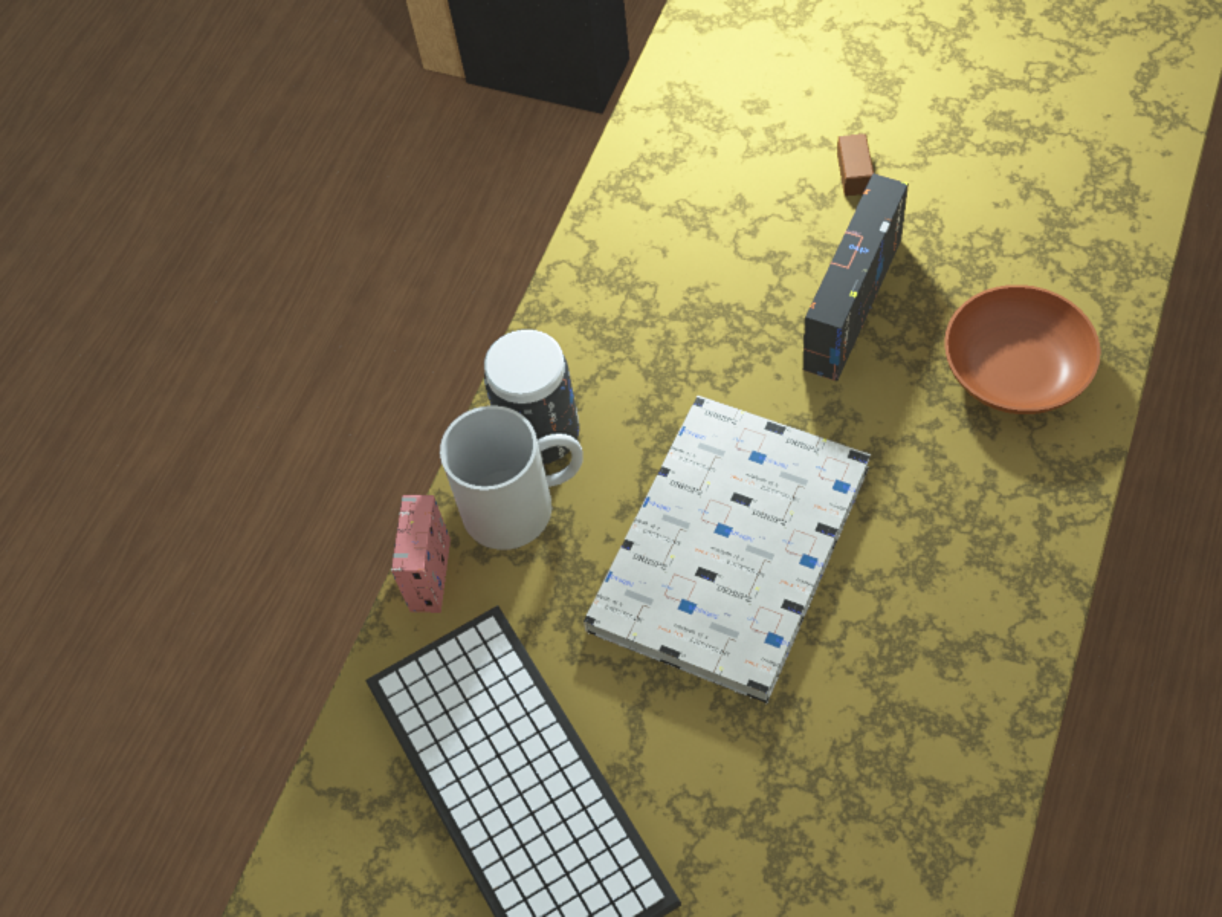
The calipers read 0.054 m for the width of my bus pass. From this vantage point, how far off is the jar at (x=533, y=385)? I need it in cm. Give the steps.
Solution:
Real span ≈ 7.2 cm
Endpoints: (489, 397), (569, 380)
Span in the image = √((569 − 489)² + (397 − 380)²) = 82 px
Focal length ≈ 1550 px
Depth = focal length × real span / span in the image = 1550 × 7.2 / 82 = 136.1 cm
